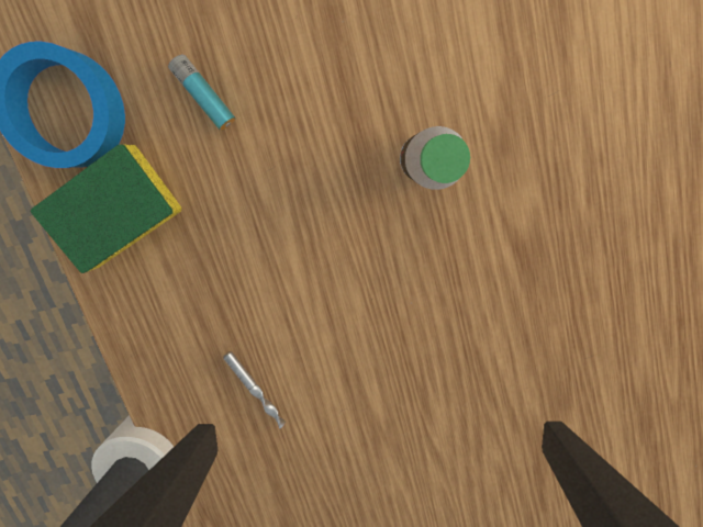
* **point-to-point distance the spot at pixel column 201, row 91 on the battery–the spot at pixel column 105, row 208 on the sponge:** 5in.
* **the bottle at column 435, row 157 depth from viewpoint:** 10in.
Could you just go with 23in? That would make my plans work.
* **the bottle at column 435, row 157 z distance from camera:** 10in.
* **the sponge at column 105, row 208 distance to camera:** 15in.
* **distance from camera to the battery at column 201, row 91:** 14in.
